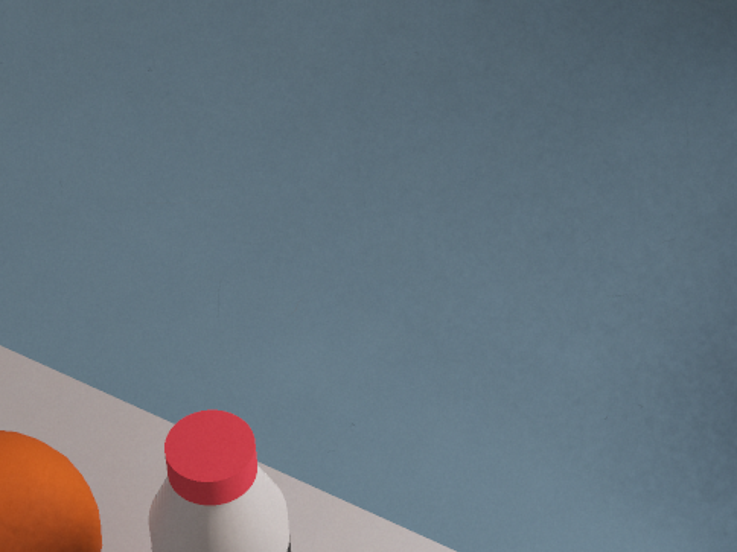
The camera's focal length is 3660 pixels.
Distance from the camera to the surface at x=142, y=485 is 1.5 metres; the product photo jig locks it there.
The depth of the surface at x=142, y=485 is 1.5 metres.
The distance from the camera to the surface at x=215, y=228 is 1.89 metres.
